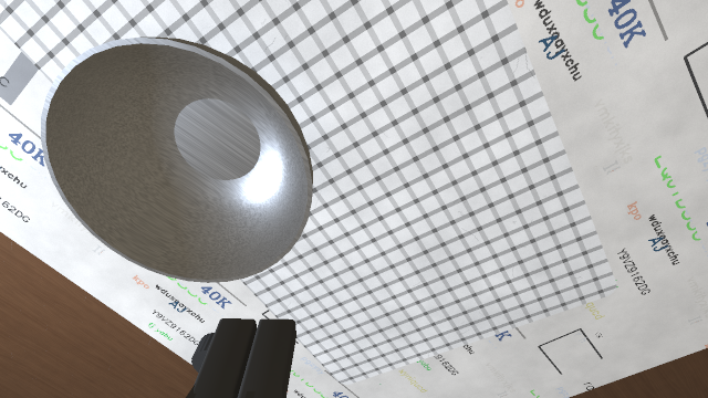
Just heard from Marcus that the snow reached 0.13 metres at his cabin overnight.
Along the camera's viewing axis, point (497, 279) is 0.366 metres out.
